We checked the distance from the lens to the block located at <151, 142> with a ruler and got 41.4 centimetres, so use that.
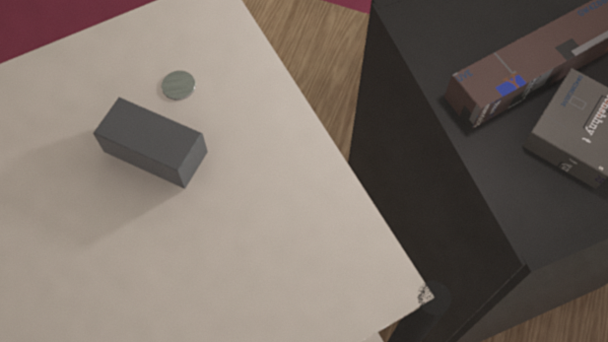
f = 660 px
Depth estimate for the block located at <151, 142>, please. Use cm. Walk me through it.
Depth ≈ 41.4 cm, as given
No estimate is needed, so the answer is 41.4 cm.
